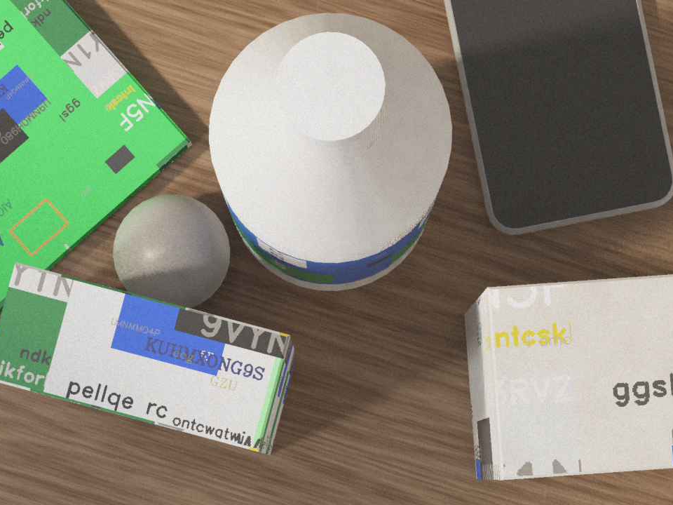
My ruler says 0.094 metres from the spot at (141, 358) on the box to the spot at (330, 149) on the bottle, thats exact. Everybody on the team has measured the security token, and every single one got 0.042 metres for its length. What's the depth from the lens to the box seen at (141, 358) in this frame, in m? 0.695
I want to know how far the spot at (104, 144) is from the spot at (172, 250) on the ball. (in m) 0.043
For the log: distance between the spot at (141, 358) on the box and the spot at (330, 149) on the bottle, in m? 0.094
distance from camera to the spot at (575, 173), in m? 0.822
